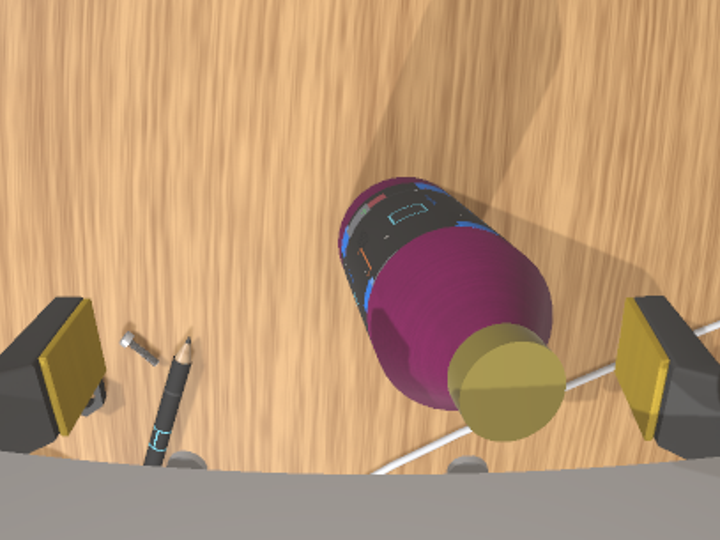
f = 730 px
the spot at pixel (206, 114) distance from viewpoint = 305 millimetres
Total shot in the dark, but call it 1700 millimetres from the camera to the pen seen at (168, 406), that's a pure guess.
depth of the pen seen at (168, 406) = 334 millimetres
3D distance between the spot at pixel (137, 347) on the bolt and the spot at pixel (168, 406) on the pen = 31 millimetres
